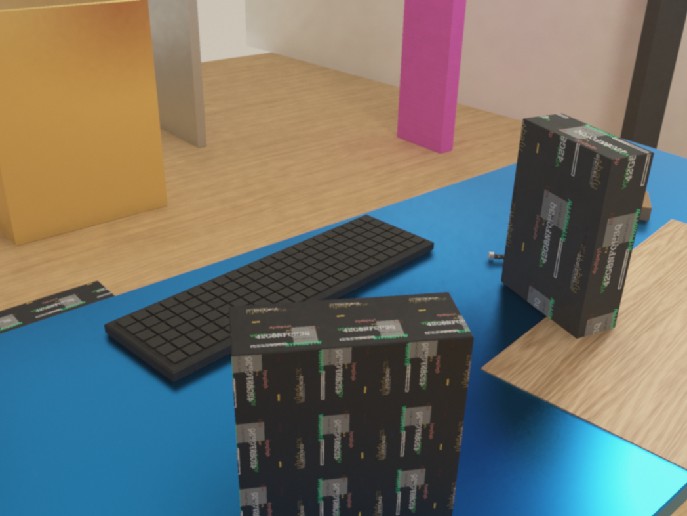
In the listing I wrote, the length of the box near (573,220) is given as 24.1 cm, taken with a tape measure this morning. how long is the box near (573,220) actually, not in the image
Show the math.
Real span = 24.1 cm (your figure)
Answer: 24.1 cm
